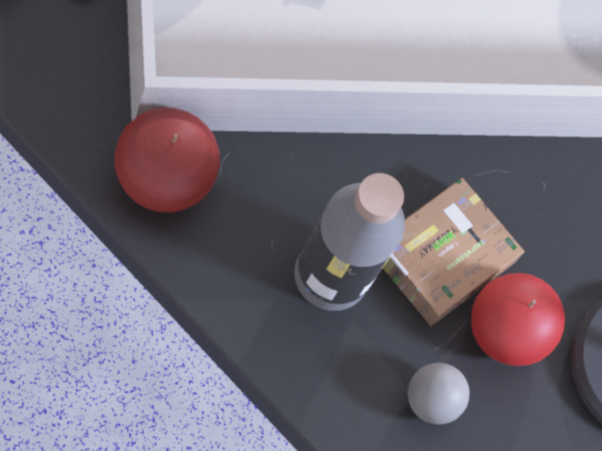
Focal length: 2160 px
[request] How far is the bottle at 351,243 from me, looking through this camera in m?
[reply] Somewhere near 1.43 meters.
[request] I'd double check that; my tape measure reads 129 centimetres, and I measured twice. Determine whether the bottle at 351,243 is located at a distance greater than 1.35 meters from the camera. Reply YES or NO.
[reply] NO.
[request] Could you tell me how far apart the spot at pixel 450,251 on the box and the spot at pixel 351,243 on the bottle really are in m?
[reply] Straight line: 0.12 meters.
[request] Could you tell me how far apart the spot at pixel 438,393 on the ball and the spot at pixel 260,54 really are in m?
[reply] 0.26 meters
